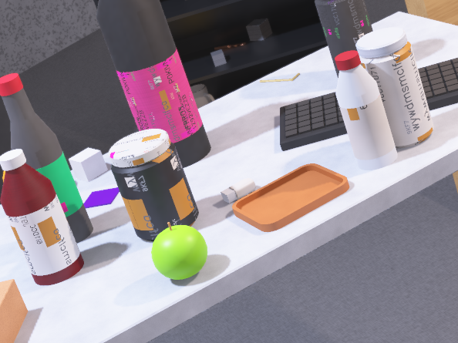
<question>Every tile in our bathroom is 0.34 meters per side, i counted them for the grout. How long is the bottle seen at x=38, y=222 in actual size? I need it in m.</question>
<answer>0.17 meters</answer>
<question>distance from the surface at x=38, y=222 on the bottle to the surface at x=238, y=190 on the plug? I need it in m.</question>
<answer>0.26 meters</answer>
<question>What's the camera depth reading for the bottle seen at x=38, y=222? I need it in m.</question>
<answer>1.55 meters</answer>
